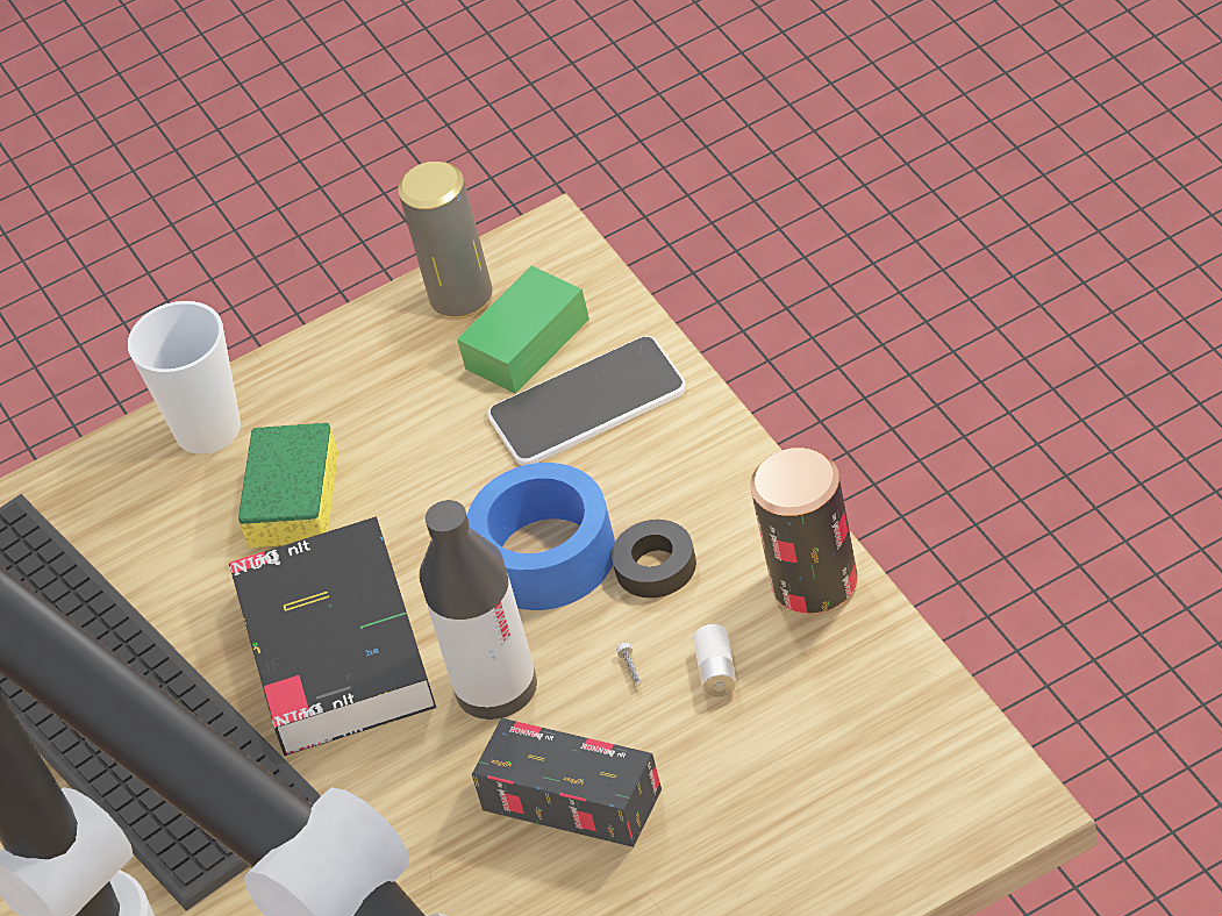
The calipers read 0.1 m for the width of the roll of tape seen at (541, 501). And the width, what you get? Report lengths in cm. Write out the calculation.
Real size ≈ 10.0 cm (given)
No estimate is needed, so the answer is 10.0 cm.
